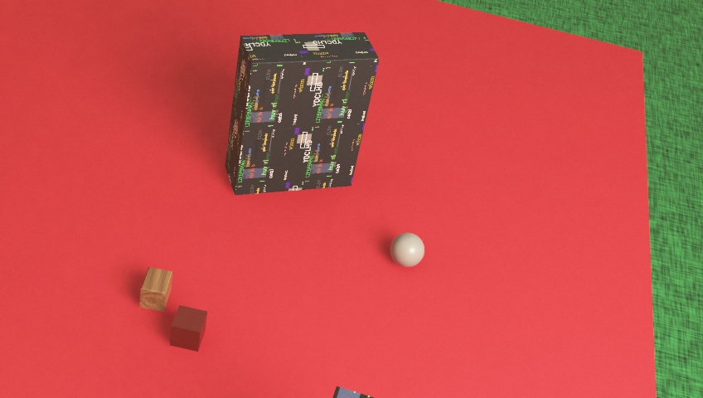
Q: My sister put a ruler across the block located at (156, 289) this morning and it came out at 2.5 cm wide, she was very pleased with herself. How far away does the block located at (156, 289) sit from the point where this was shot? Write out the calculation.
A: Actual size ~ 2.5 cm (given)
Edge pixels: (142, 286), (169, 292)
Size in the image = sqrt((169 - 142)**2 + (292 - 286)**2) = 28 px
Focal length ~ 1070 px
Depth = focal length * actual size / size in the image = 1070 * 2.5 / 28 = 95.5 cm
